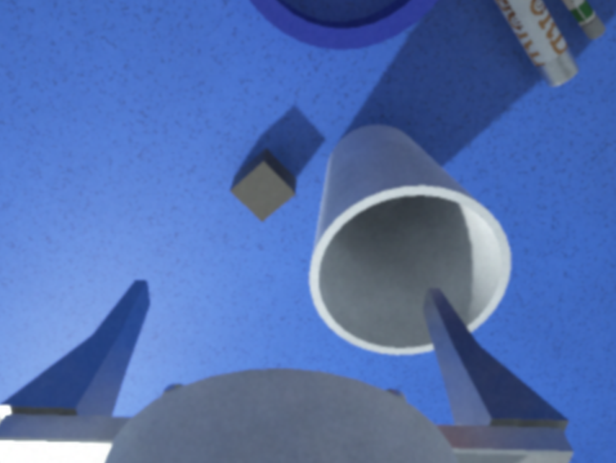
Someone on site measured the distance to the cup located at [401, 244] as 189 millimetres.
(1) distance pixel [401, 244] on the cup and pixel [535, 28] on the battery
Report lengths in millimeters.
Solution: 82
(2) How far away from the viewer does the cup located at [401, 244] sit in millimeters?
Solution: 189
